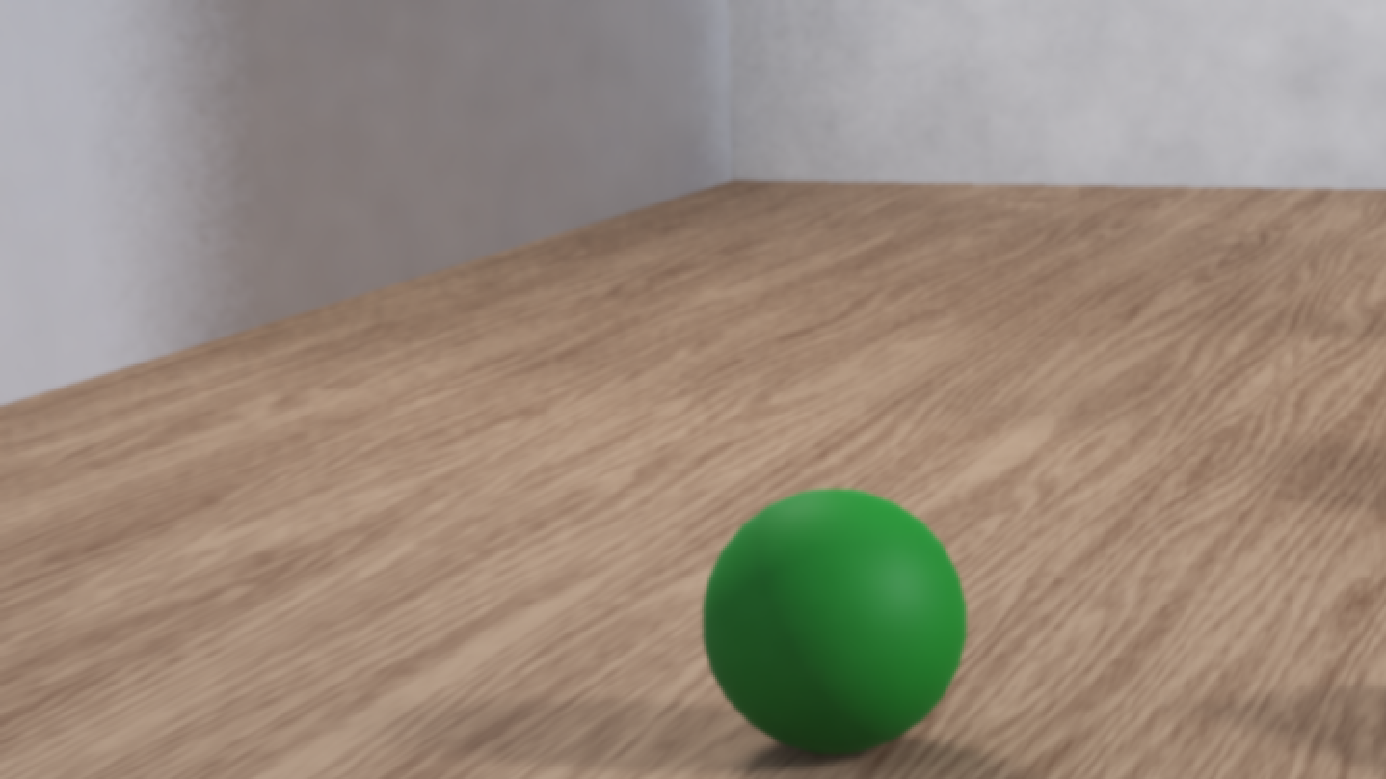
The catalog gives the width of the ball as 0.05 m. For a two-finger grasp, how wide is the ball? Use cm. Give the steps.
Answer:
Physical span: about 5.0 cm (as stated)
Answer: 5.0 cm
